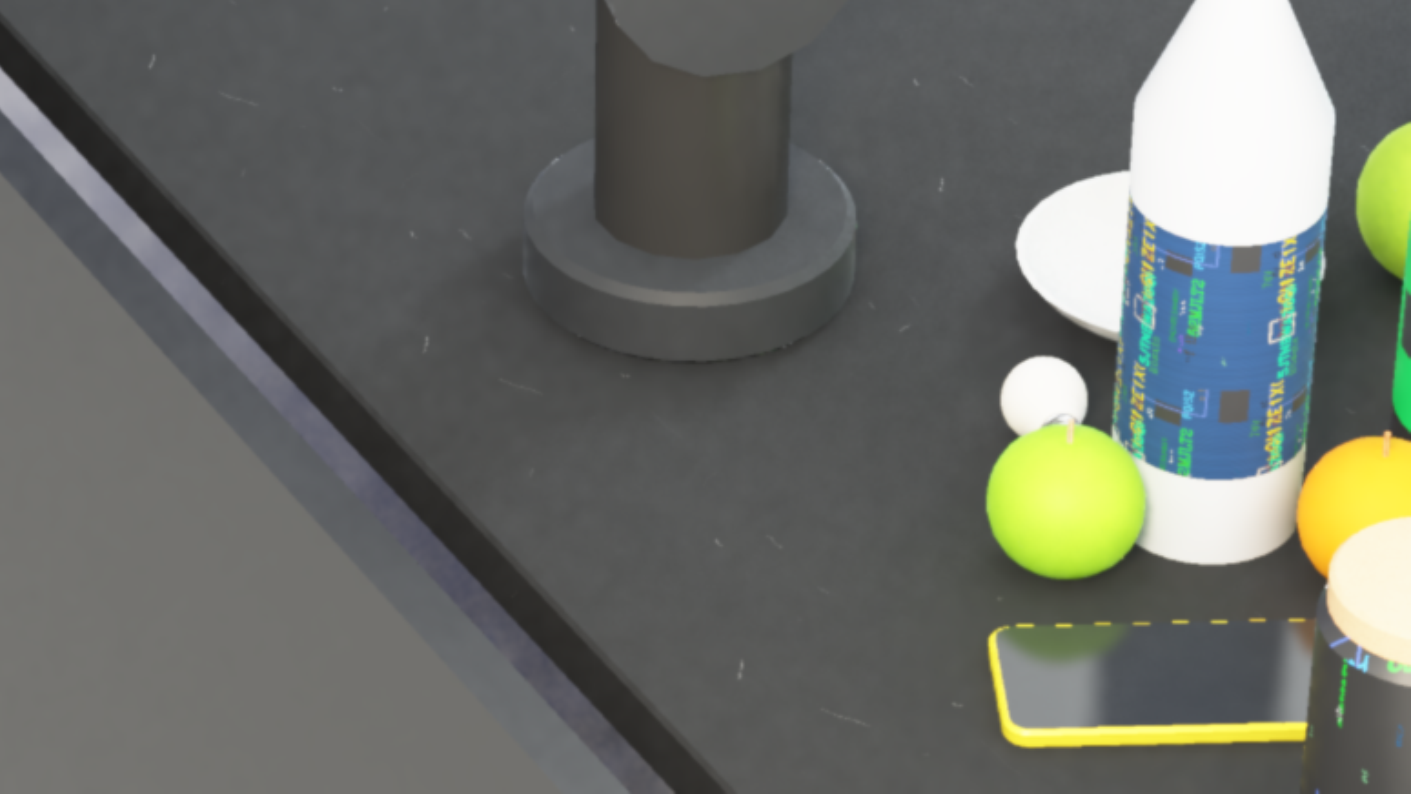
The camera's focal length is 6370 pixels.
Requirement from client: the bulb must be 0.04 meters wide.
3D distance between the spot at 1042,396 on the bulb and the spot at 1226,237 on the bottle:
0.16 meters
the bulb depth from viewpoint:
2.55 meters
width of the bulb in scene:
0.03 meters
